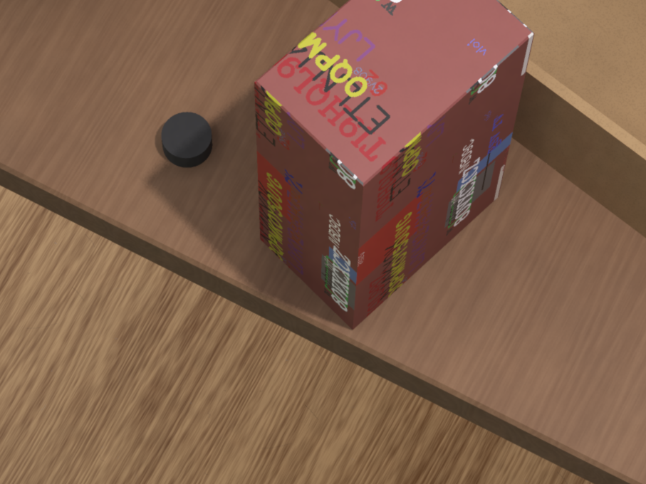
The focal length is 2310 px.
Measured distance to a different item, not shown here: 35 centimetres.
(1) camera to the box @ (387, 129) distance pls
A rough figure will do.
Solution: 92 centimetres.
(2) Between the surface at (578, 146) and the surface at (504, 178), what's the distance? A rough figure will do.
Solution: 5 centimetres.
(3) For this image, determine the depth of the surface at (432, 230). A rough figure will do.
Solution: 106 centimetres.
